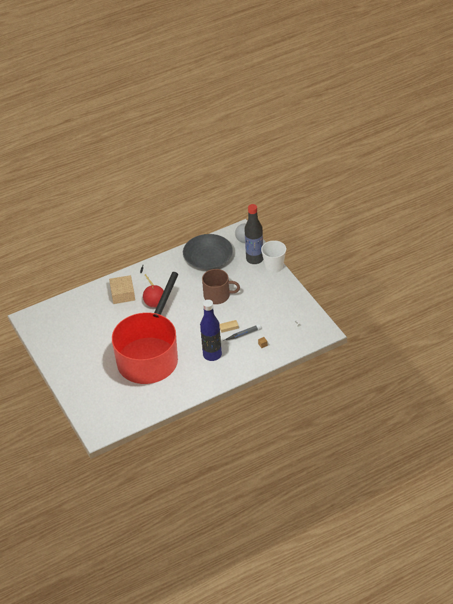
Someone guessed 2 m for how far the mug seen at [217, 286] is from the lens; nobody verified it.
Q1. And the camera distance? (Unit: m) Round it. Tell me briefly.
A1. The mug seen at [217, 286] sits about 4.1 m away.

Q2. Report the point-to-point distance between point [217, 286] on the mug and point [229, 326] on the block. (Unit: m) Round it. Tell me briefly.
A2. roughly 0.2 m

